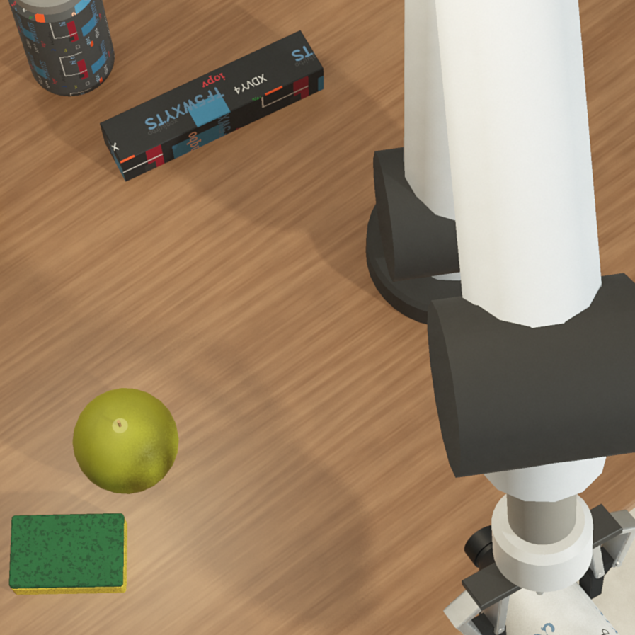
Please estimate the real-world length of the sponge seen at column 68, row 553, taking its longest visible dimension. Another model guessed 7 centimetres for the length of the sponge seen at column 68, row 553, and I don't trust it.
around 9 centimetres
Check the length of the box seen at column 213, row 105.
around 19 centimetres
